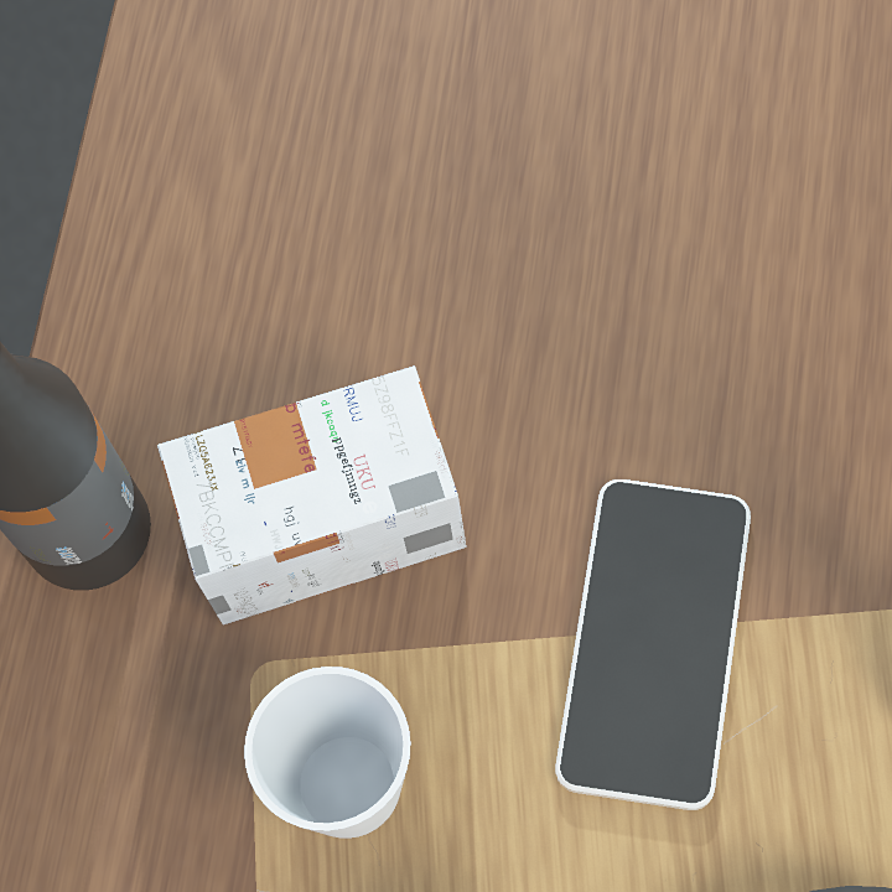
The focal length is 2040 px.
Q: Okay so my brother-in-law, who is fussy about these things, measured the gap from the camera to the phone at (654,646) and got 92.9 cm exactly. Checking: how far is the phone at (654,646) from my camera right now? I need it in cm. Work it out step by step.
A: Distance = 92.9 cm (given)
So the depth is 92.9 cm.
